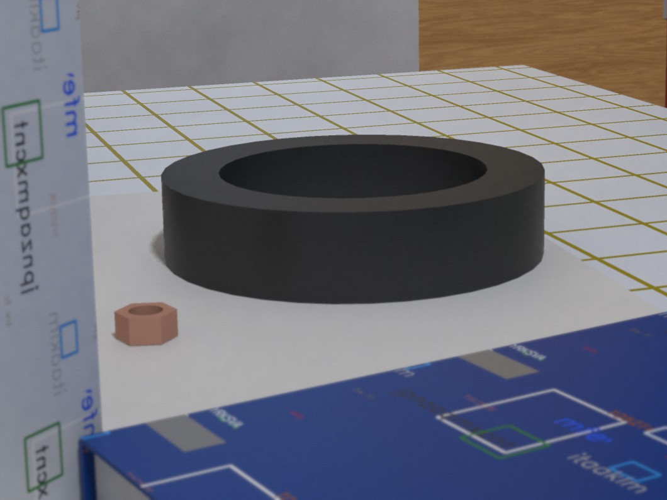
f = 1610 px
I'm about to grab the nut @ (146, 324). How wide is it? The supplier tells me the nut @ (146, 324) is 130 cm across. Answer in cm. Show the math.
130 cm can't be right, so I'll go by the picture.
Depth ≈ 38.0 cm
Edges: (115, 325), (177, 322)
Apparent size = √((177 − 115)² + (325 − 322)²) = 62 px
Actual size = depth × apparent size / focal length = 38.0 × 62 / 1610 = 1.5 cm
